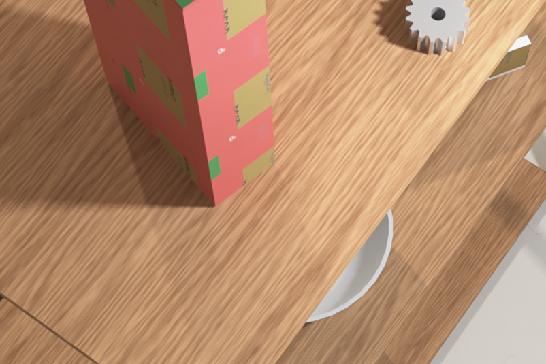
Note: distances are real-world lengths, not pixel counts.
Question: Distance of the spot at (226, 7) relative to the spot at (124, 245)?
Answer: About 18.8 cm, straight-line.

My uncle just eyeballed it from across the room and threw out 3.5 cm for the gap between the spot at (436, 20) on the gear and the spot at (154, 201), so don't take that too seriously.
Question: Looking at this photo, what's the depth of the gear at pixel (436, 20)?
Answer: 73.7 cm or so.

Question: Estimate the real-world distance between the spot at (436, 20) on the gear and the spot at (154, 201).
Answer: roughly 17.5 cm

